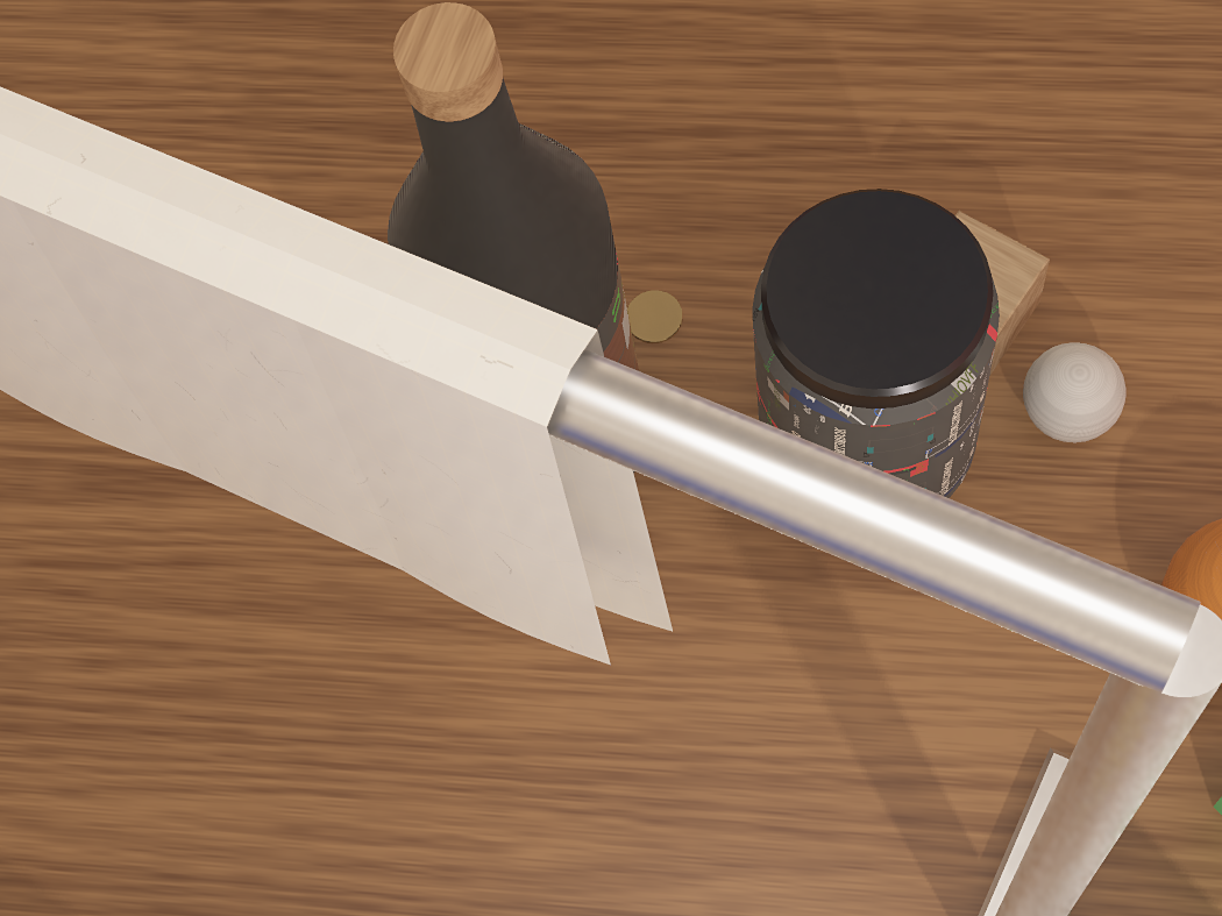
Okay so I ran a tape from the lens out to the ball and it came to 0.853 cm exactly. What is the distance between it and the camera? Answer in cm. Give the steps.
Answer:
0.853 cm can't be right, so I'll go by the picture.
True span ≈ 3.9 cm
Edges: (1023, 392), (1125, 392)
Span in pixels = 1125 - 1023 = 102 px
Focal length ≈ 2170 px
Distance = focal length × true span / span in pixels = 2170 × 3.9 / 102 = 83.0 cm
